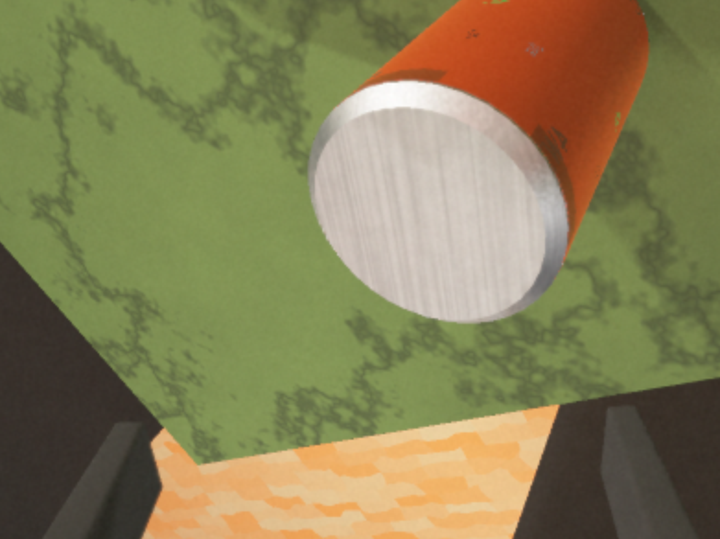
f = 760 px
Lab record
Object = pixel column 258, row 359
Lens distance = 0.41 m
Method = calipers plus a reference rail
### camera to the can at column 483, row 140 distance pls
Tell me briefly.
Depth: 0.142 m.

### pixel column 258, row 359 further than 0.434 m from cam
No

